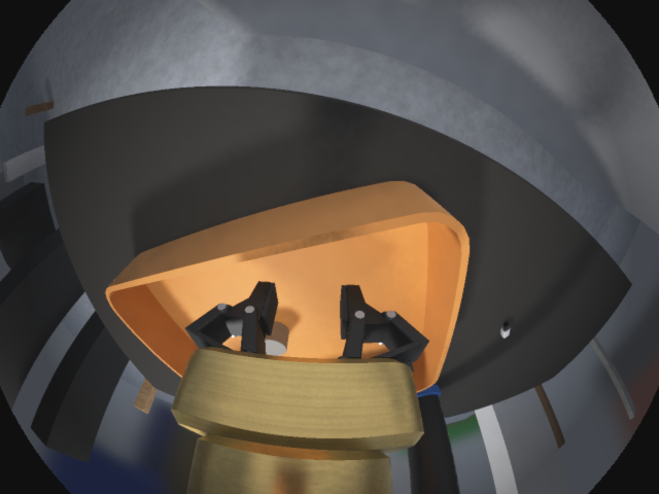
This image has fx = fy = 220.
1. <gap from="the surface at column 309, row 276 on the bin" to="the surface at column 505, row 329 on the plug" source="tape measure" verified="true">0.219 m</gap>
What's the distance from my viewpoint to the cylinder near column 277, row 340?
0.146 m
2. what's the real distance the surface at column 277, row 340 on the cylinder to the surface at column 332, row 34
0.599 m
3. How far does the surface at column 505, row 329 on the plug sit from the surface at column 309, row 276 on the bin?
0.219 m
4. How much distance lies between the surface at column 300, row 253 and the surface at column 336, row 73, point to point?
0.546 m
